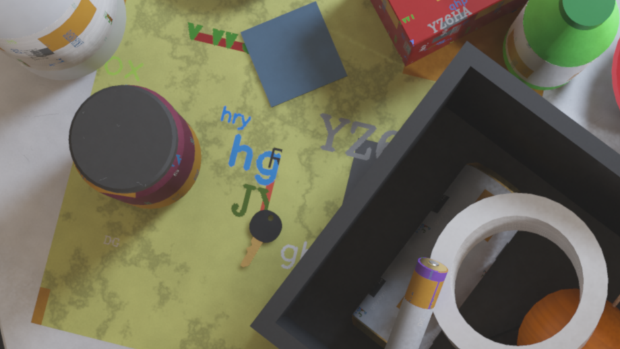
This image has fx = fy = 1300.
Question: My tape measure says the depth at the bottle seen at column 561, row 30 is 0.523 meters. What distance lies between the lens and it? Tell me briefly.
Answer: The range from the camera to the bottle seen at column 561, row 30 is 0.523 meters.

